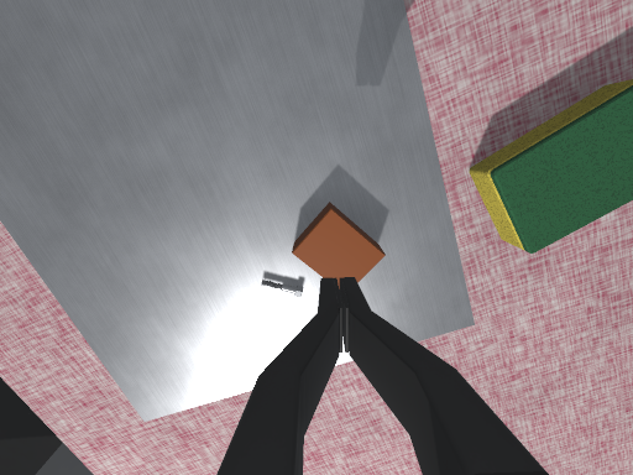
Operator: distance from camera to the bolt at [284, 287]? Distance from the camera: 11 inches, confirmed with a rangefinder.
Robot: The bolt at [284, 287] has a depth from the camera of 11 inches.
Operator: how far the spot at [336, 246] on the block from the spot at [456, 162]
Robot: A straight line from the spot at [336, 246] on the block to the spot at [456, 162] would be 5.2 inches long.
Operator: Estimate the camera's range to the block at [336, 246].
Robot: The z-distance from the camera to the block at [336, 246] is 9.5 inches.
